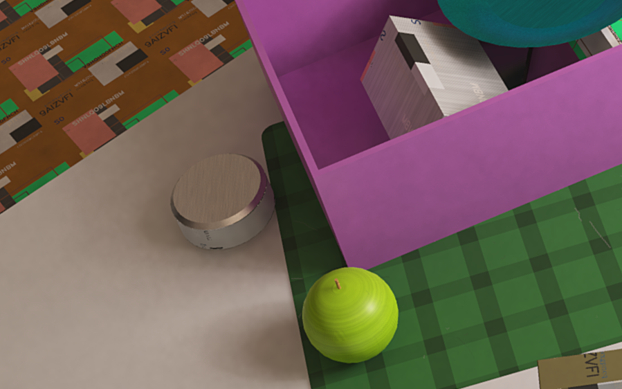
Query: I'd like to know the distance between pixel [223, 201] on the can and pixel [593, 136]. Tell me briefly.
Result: roughly 1 ft
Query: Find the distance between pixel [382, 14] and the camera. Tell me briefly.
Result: Roughly 4.9 ft.
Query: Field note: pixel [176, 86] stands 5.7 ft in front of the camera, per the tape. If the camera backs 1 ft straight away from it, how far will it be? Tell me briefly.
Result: That comes to 6.7 ft.
